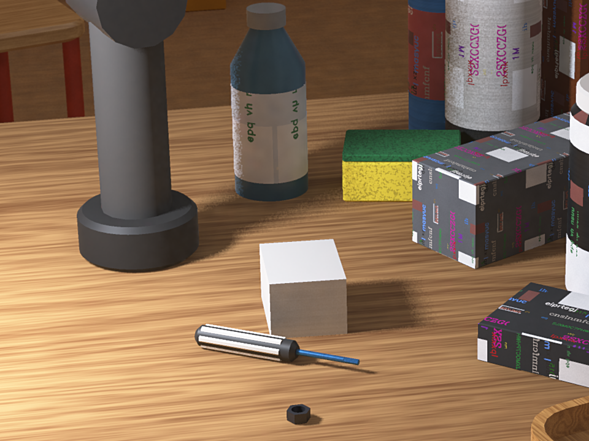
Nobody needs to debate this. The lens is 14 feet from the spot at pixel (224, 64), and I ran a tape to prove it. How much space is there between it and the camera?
14 feet
